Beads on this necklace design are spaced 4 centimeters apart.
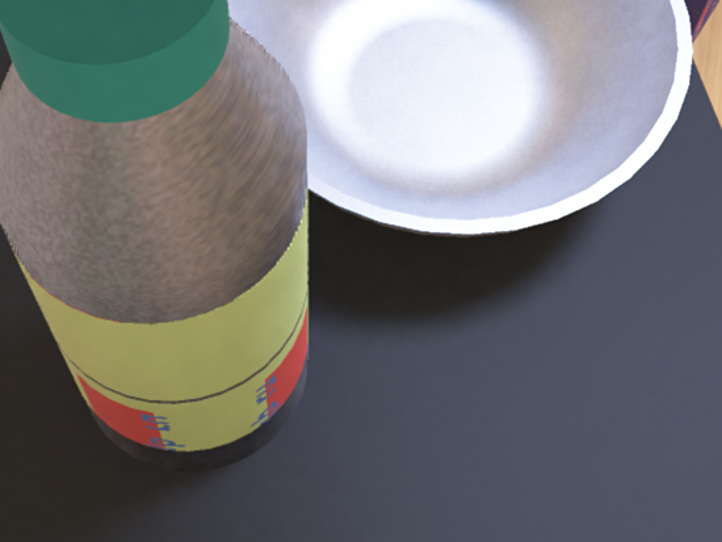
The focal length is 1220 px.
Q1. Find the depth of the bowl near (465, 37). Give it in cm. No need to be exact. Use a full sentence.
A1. In camera coordinates, the bowl near (465, 37) has a depth of 31 centimeters.

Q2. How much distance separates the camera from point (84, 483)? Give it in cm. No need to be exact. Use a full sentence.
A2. The distance between the lens and point (84, 483) is 26 centimeters.

